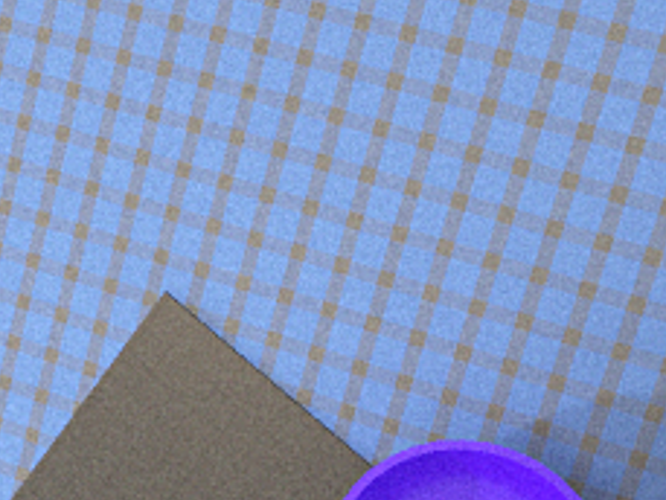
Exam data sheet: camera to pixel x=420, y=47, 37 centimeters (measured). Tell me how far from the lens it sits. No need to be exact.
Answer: 37 centimeters.
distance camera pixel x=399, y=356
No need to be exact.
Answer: About 38 centimeters.
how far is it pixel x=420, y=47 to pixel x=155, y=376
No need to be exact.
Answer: About 15 centimeters.
